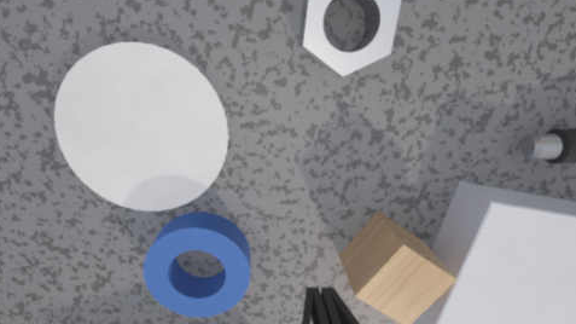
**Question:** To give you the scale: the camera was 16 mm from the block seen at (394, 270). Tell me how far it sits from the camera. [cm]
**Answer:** I think there's been a mix-up: it looks like 16.4 centimeters, not 16 mm.

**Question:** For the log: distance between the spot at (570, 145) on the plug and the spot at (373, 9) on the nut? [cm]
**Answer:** 12 centimeters

